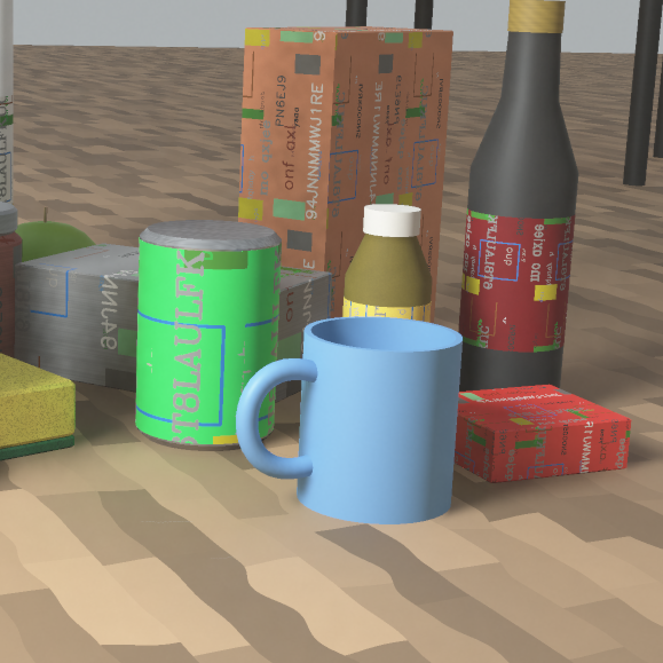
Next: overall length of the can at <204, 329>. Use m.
0.122 m
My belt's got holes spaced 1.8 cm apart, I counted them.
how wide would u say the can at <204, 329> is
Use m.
0.072 m
